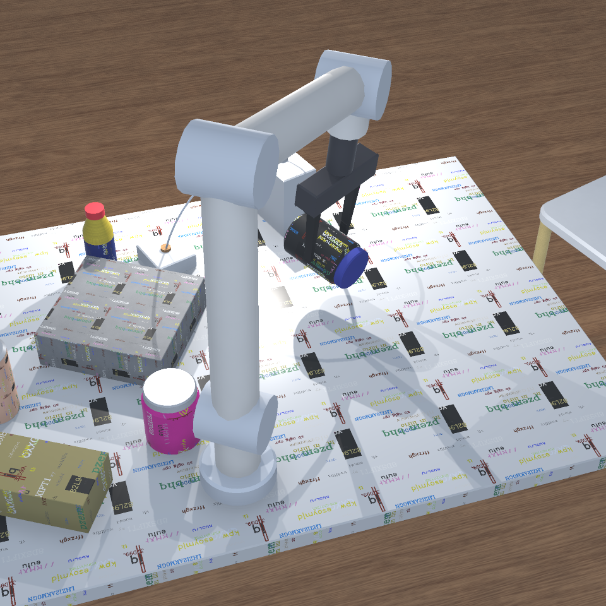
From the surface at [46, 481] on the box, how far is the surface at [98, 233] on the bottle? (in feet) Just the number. 1.5
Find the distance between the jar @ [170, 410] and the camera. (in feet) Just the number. 4.7
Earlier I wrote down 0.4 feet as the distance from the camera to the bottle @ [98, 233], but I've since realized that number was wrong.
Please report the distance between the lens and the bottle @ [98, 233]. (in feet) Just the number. 5.5
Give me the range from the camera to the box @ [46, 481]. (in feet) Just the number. 4.5
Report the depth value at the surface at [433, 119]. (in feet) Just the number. 11.2
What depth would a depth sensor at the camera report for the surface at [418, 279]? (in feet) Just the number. 5.8
